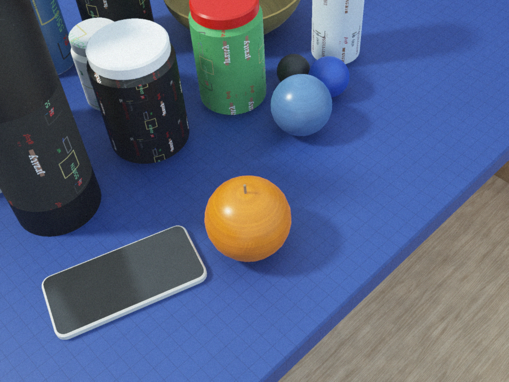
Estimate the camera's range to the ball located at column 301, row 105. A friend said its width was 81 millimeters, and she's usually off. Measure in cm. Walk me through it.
Real span ≈ 6.4 cm
Endpoints: (271, 105), (331, 105)
Span in pixels = 331 − 271 = 60 px
Focal length ≈ 620 px
Depth = focal length × real span ÷ span in pixels = 620 × 6.4 ÷ 60 = 66.1 cm
